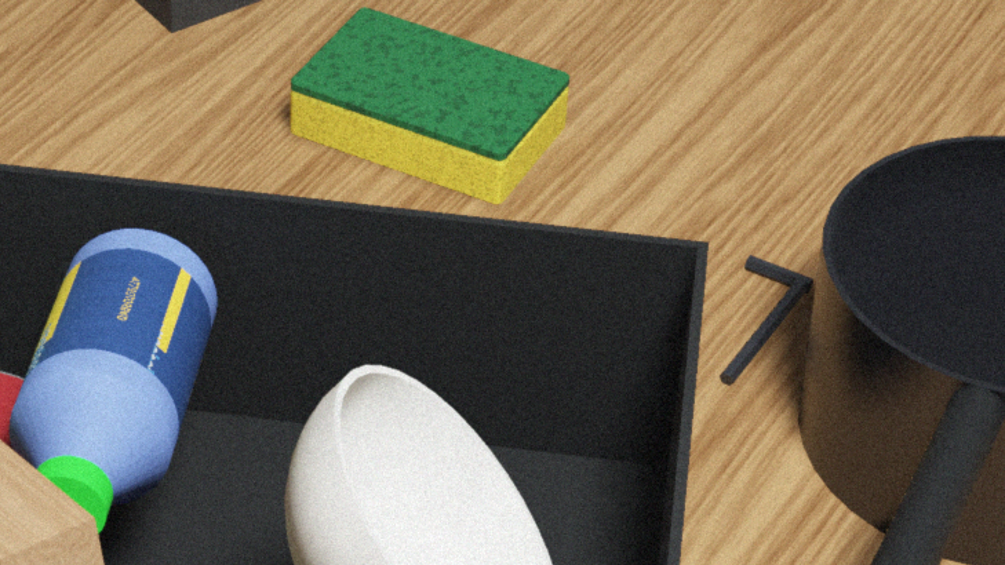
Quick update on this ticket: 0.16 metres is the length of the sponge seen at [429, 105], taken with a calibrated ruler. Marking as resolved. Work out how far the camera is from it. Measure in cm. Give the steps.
Actual size ≈ 16.0 cm (from the question)
Opposite edges: (306, 63), (548, 144)
Size in the image = sqrt((548 - 306)^2 + (144 - 63)^2) = 255 px
Focal length ≈ 2860 px
Depth = focal length * actual size / size in the image = 2860 * 16.0 / 255 = 179.5 cm
